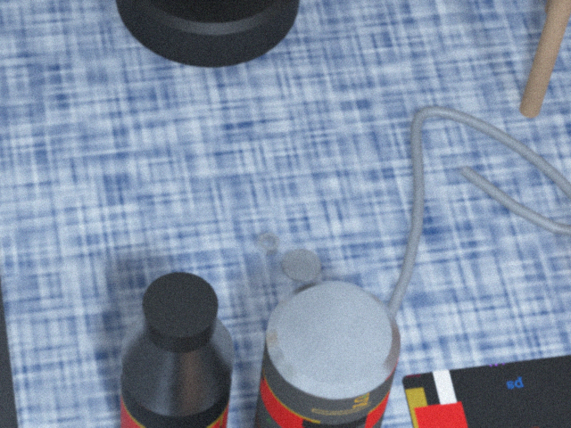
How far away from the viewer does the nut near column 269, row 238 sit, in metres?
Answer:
0.907
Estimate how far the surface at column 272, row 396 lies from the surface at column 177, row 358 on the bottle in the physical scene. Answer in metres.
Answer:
0.041
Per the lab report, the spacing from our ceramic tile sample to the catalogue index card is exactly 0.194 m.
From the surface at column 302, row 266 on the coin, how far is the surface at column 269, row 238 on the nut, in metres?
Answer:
0.022
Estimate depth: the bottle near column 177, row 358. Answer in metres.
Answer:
0.745
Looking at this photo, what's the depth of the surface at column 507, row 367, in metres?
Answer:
0.879
